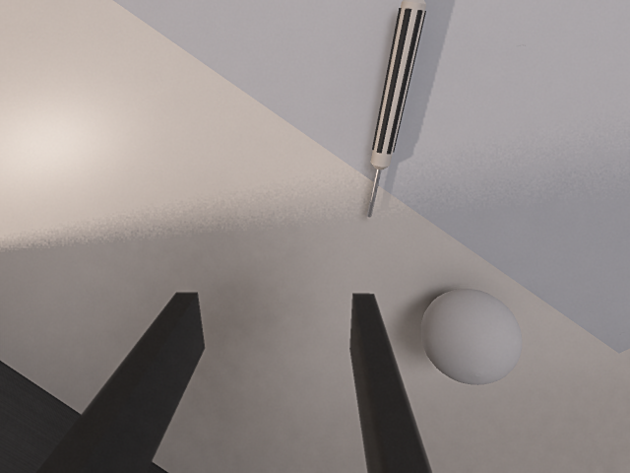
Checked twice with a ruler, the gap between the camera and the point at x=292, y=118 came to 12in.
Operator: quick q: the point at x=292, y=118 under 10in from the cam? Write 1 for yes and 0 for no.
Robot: 0
